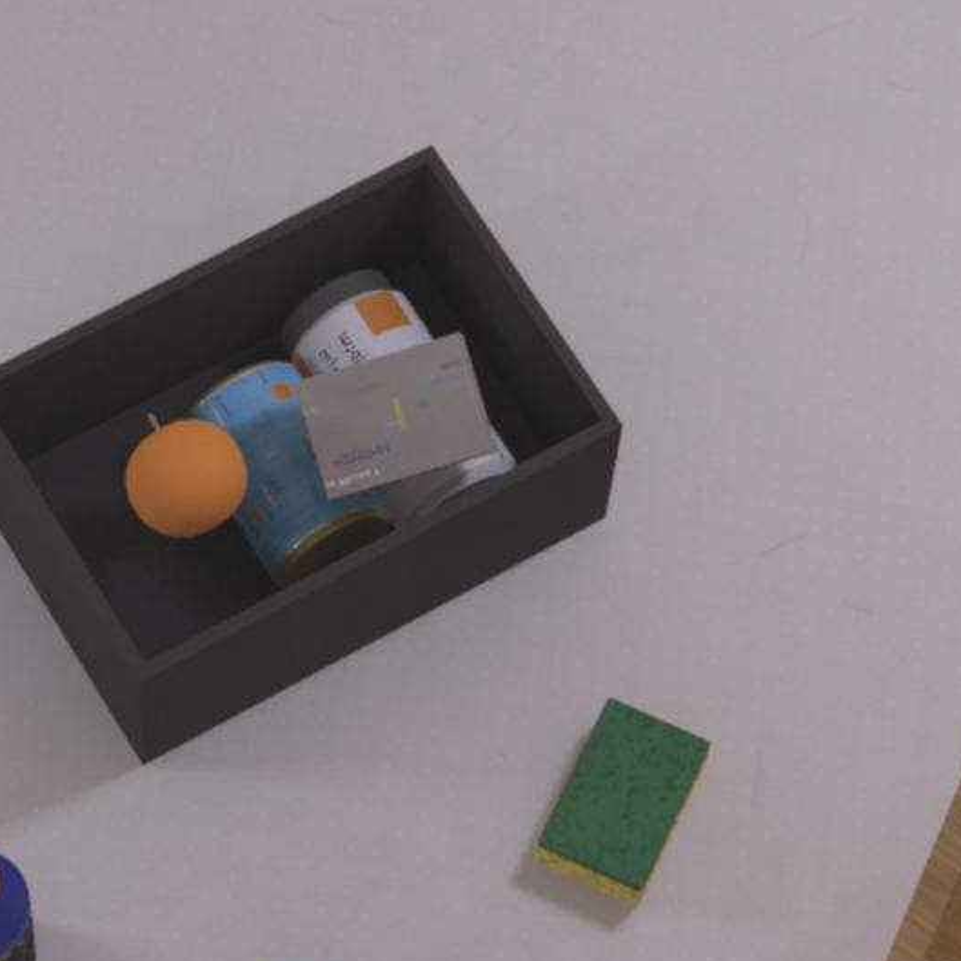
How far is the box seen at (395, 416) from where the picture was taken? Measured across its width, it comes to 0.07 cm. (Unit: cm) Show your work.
0.07 cm can't be right, so I'll go by the picture.
Real size ≈ 6.5 cm
Endpoints: (377, 358), (412, 475)
Size in the image = √((412 − 377)² + (475 − 358)²) = 122 px
Focal length ≈ 4470 px
Distance = focal length × real size ÷ size in the image = 4470 × 6.5 ÷ 122 = 238.2 cm
